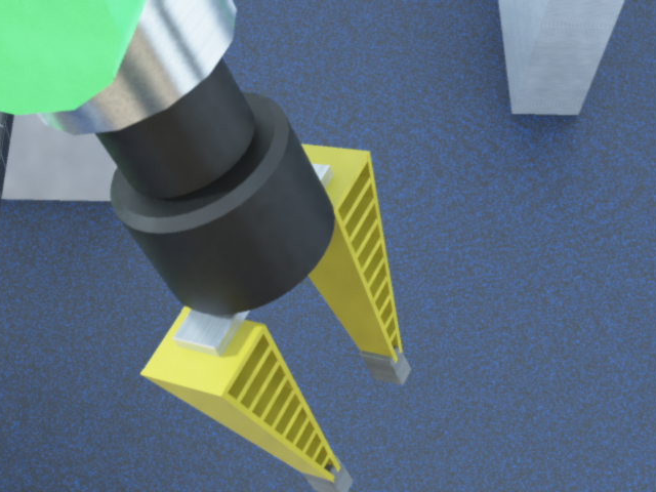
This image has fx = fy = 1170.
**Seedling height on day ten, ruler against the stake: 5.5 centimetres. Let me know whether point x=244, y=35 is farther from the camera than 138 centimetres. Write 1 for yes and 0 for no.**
1

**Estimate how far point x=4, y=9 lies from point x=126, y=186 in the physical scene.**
Going straight from point x=126, y=186 to point x=4, y=9 covers 11.4 centimetres.

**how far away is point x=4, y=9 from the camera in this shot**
The distance from the camera to point x=4, y=9 is 30 centimetres.

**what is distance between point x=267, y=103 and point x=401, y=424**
Point x=267, y=103 and point x=401, y=424 are 131.1 centimetres apart.

